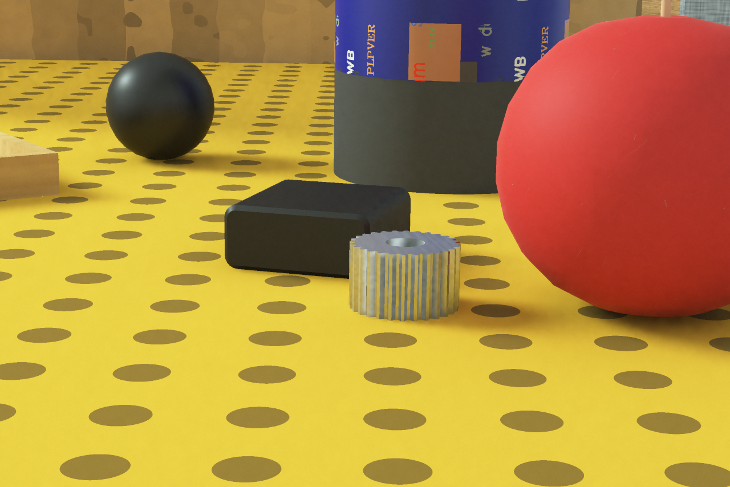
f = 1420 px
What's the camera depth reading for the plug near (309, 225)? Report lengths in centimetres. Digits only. 38.5
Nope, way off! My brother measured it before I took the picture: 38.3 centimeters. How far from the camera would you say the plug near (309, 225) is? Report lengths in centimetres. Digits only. 38.3
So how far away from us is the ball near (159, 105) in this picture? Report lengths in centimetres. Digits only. 54.3
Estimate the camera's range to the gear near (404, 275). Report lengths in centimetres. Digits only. 34.2
